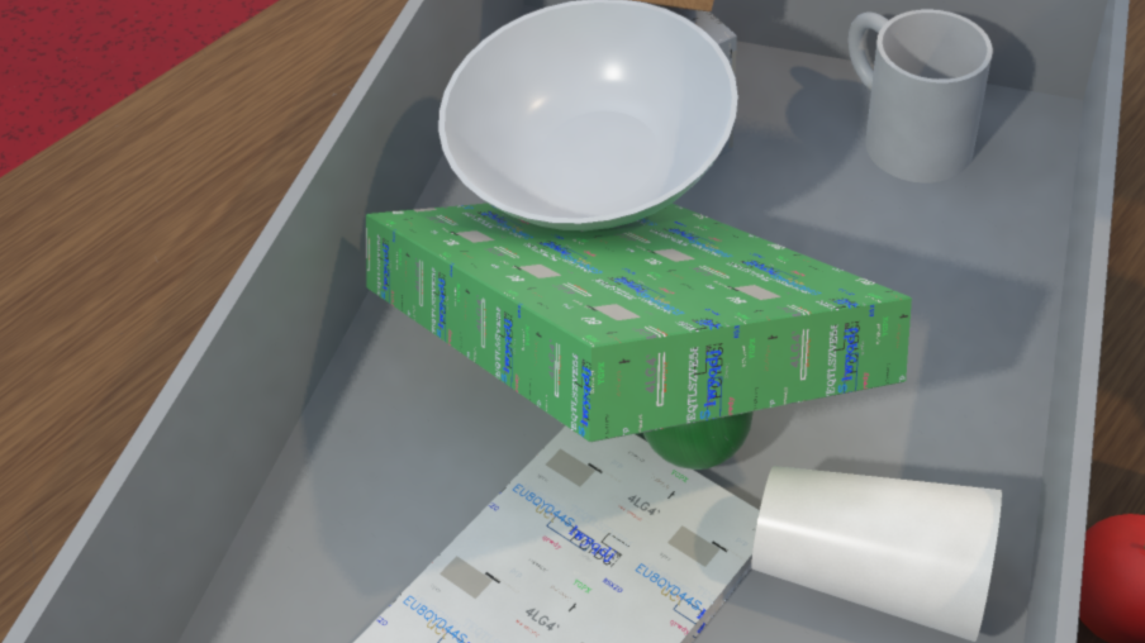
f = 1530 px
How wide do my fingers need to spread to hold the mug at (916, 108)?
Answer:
6.7 centimeters
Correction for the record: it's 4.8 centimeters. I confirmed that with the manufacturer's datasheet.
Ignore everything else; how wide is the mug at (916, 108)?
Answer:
4.8 centimeters
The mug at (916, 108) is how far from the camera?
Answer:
64.9 centimeters
